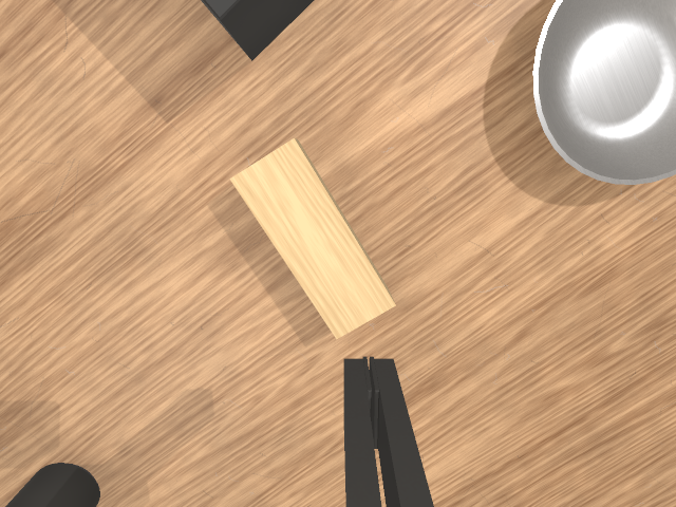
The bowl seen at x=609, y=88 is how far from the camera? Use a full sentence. The distance from the camera to the bowl seen at x=609, y=88 is 252 mm.
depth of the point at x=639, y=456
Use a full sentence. The point at x=639, y=456 has a depth from the camera of 326 mm.
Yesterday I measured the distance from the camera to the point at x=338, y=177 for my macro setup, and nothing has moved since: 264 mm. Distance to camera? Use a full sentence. The camera is separated from the point at x=338, y=177 by 264 mm.
